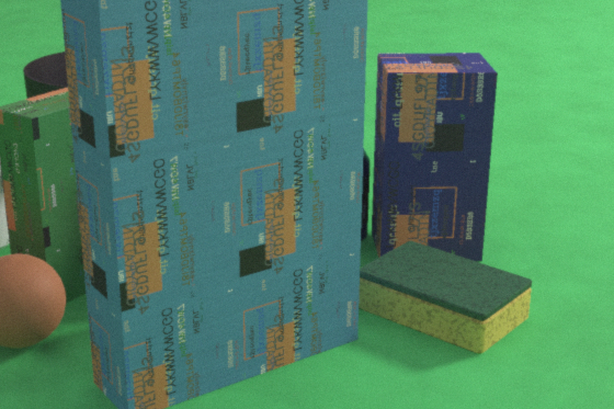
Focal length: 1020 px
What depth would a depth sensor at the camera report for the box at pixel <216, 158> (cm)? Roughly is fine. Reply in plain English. The depth at the box at pixel <216, 158> is 63 cm.
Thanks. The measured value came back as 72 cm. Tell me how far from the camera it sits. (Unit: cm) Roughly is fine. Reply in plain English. Relative to the camera, the box at pixel <216, 158> sits at a depth of 72 cm.
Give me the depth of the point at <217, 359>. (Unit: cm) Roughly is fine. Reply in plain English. The distance from the camera to the point at <217, 359> is 78 cm.
